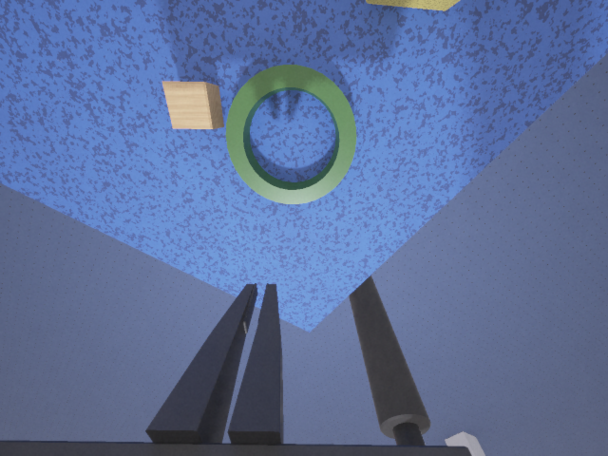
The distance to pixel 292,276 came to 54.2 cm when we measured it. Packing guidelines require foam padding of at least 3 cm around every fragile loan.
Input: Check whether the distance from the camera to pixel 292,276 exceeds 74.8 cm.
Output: No.
